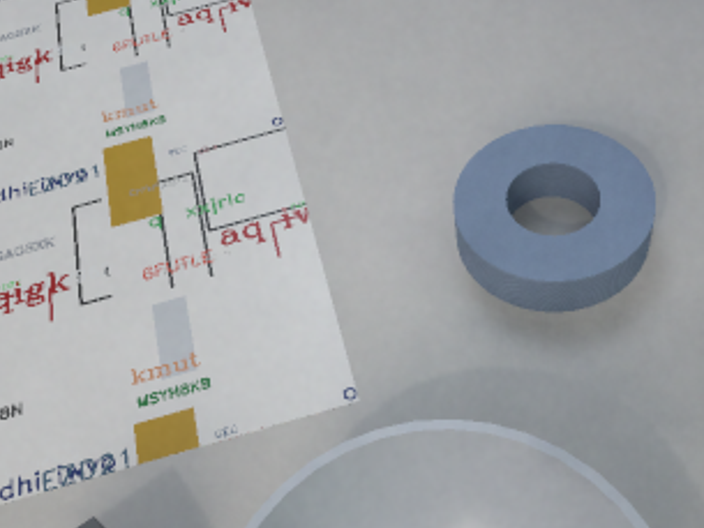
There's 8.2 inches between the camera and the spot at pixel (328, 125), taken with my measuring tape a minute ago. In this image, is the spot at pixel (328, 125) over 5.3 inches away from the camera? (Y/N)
Y

